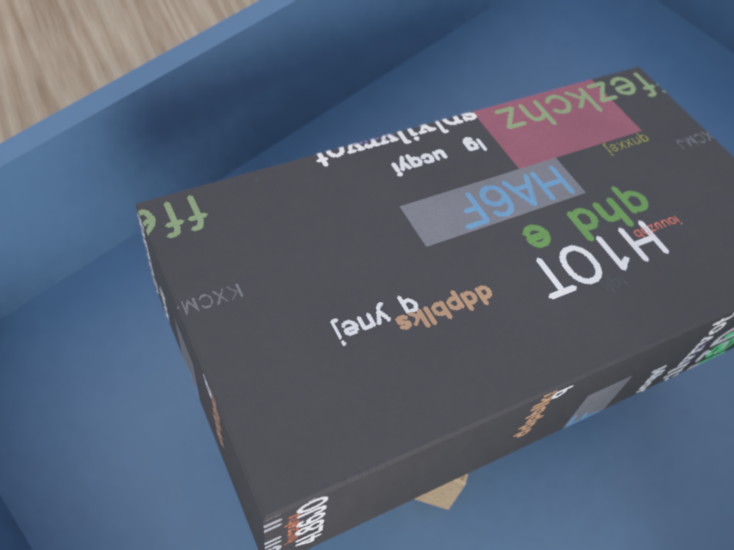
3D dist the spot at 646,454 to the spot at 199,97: 21.5 cm
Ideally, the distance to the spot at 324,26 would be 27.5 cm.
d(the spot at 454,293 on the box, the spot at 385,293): 1.8 cm
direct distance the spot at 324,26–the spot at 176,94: 7 cm
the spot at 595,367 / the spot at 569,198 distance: 5.6 cm
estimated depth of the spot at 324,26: 29.2 cm
